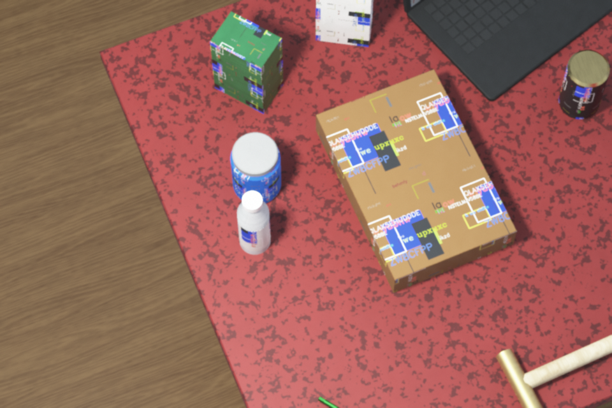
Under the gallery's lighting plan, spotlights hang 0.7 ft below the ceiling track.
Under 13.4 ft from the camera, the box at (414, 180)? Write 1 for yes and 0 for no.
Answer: 1
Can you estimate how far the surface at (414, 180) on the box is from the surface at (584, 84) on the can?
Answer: 1 ft
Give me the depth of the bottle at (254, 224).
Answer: 9.5 ft
